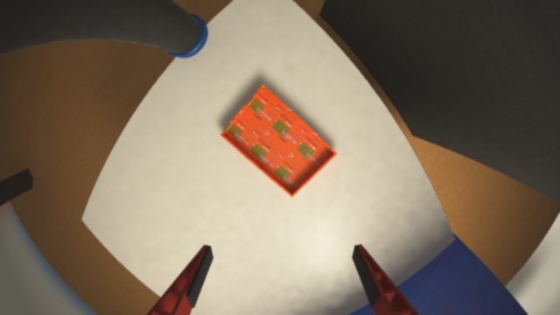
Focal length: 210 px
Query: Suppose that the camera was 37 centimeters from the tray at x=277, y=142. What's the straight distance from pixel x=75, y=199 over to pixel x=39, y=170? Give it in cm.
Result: 73 centimeters
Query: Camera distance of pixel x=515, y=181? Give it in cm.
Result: 109 centimeters
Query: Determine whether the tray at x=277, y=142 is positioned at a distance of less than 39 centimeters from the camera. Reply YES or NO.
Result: YES
